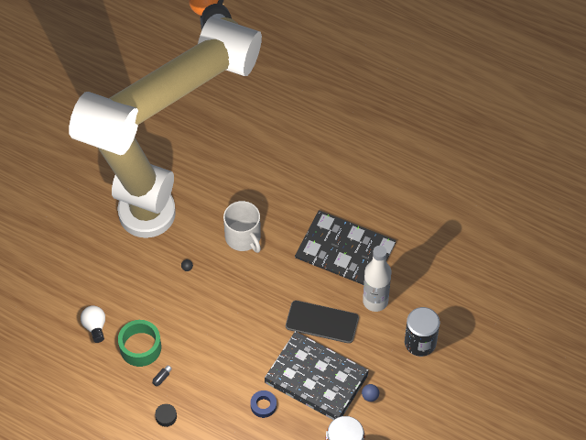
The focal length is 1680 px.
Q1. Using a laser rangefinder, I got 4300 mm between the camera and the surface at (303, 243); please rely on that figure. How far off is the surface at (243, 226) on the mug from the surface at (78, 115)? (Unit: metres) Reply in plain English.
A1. I get 0.73 metres.

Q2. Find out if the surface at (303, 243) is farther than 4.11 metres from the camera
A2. Yes

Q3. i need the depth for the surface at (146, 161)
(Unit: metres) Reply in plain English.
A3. The depth is 4.06 metres.

